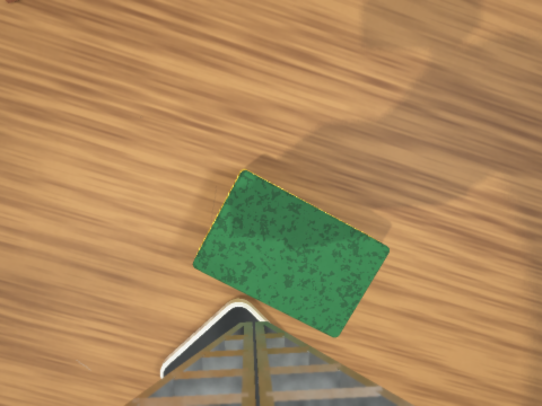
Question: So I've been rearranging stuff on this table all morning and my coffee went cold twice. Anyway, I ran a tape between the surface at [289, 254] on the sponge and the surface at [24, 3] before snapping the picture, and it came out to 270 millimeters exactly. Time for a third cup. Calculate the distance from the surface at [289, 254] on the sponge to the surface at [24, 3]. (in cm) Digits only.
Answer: 27

